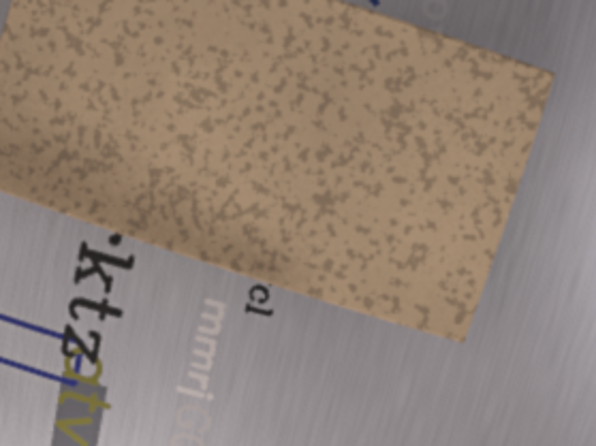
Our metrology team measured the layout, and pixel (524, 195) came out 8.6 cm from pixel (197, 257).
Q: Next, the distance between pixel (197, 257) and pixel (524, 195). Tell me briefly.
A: From pixel (197, 257) to pixel (524, 195) it is 8.6 cm.
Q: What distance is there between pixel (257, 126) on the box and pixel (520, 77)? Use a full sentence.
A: Measured in 3D, the distance from pixel (257, 126) on the box to pixel (520, 77) is 6.3 cm.
